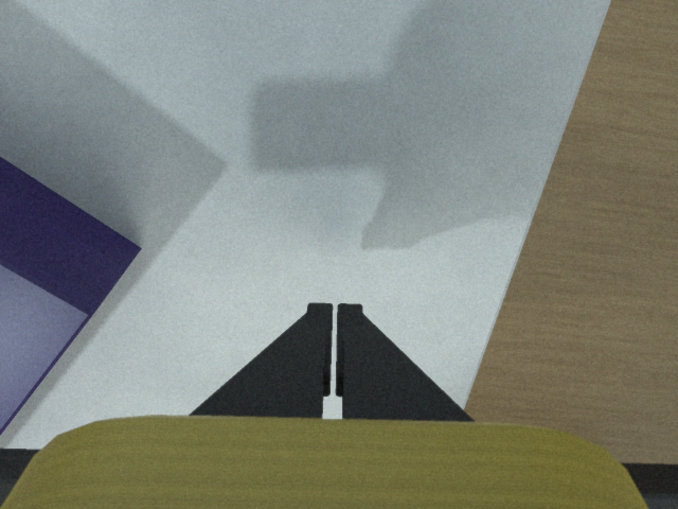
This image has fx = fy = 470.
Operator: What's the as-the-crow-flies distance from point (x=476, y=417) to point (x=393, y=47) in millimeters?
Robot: 1330 millimetres.
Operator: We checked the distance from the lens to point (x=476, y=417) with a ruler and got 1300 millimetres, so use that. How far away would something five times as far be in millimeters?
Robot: 6500 millimetres.
